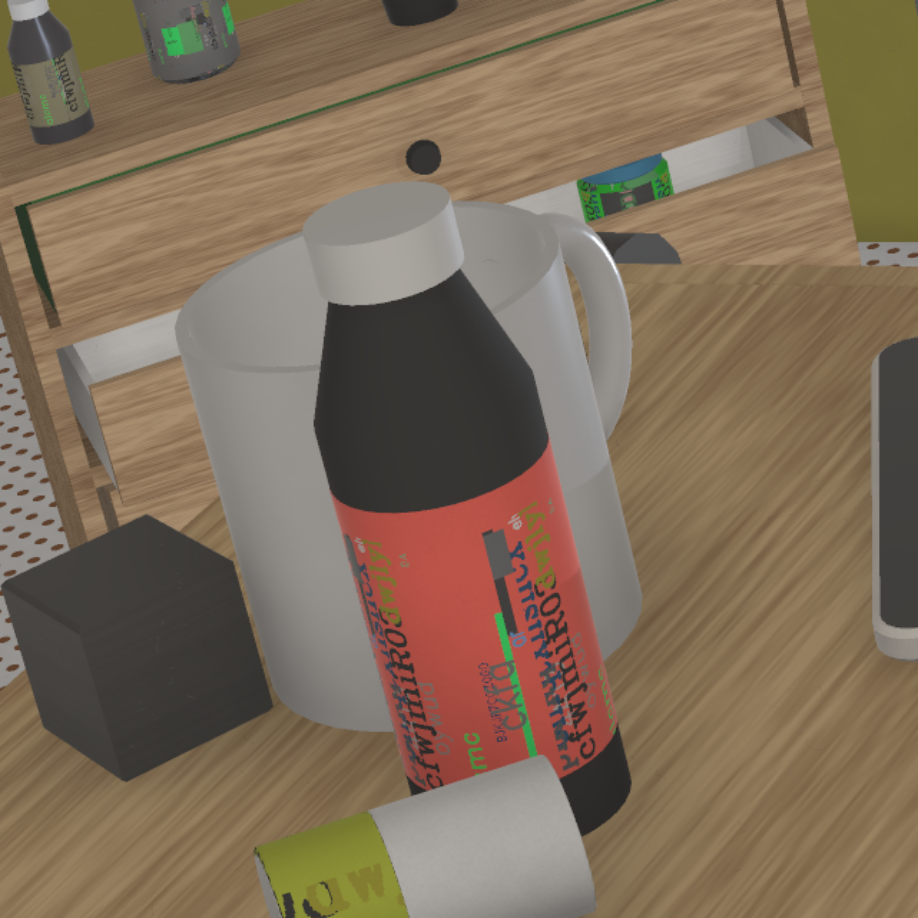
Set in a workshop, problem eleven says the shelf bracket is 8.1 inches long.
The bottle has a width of 1.8 inches.
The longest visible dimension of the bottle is 4.8 inches.
